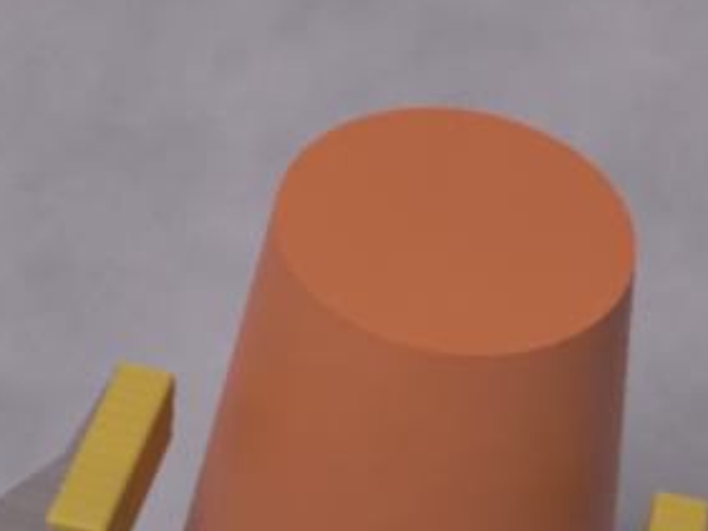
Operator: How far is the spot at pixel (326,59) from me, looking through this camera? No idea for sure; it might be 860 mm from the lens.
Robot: about 657 mm
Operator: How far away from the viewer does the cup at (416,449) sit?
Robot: about 296 mm
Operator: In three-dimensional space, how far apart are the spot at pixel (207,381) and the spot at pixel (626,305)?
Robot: about 326 mm
